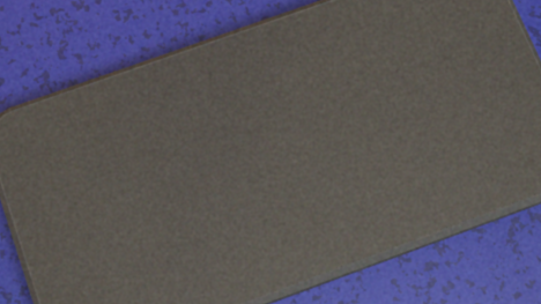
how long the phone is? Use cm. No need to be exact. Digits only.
15

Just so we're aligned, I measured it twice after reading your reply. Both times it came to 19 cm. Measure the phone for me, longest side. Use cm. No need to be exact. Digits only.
19

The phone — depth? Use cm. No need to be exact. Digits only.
48

